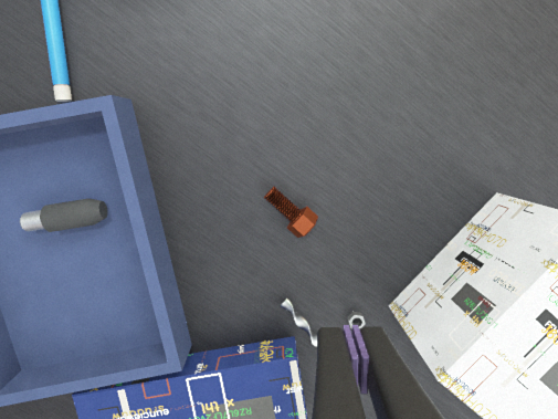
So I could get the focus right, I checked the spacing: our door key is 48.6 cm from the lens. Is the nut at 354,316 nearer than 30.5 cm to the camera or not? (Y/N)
Y
